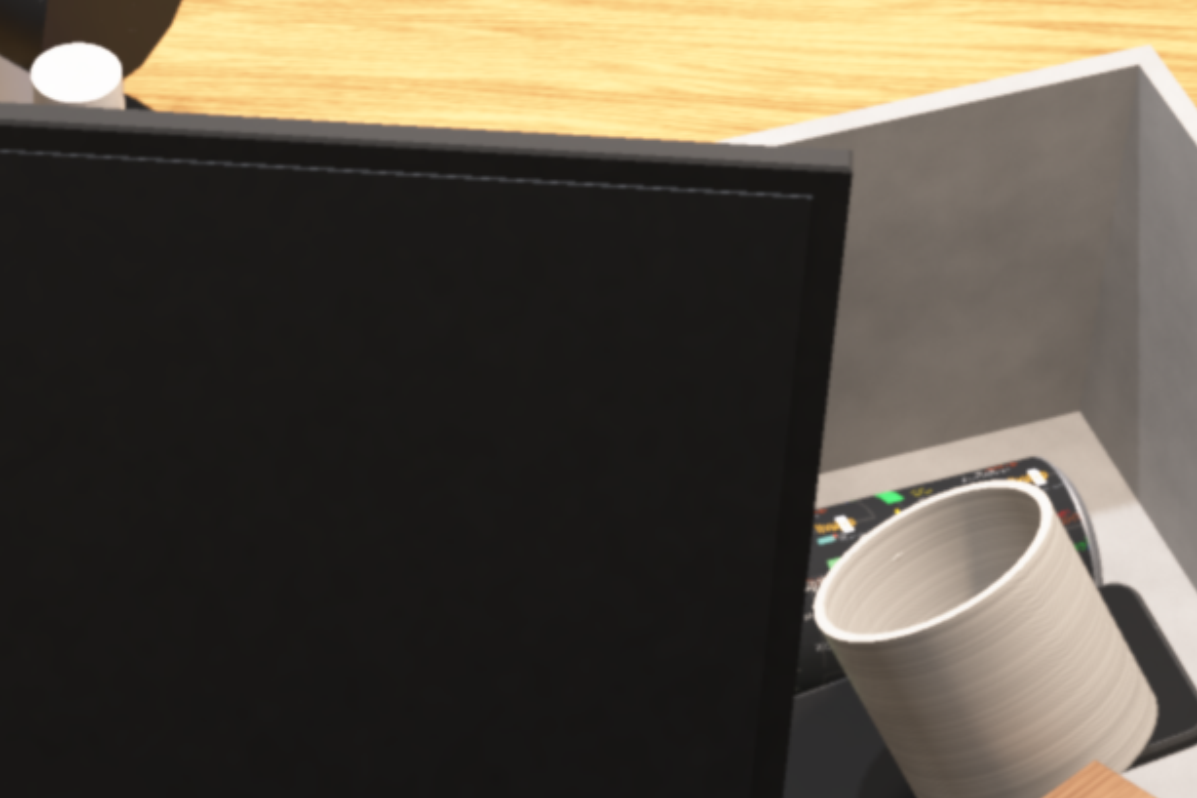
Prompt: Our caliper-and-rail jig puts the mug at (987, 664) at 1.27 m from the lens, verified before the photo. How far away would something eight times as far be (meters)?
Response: 10.16

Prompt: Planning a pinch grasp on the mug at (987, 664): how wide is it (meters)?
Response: 0.08

